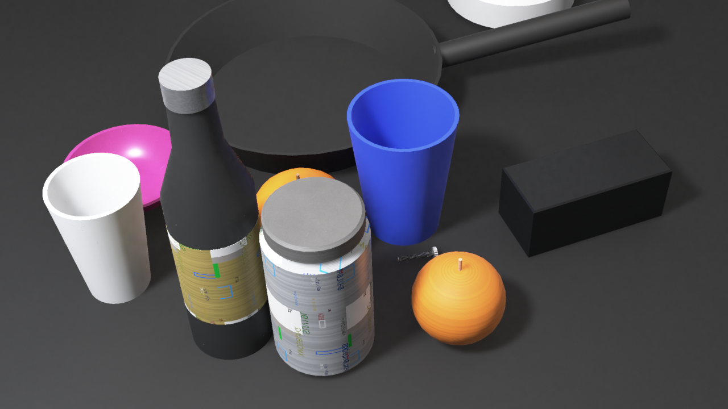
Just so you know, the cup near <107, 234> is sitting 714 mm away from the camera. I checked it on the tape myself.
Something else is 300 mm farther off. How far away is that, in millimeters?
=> 1014 mm.
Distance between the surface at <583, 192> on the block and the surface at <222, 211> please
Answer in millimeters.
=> About 282 mm.
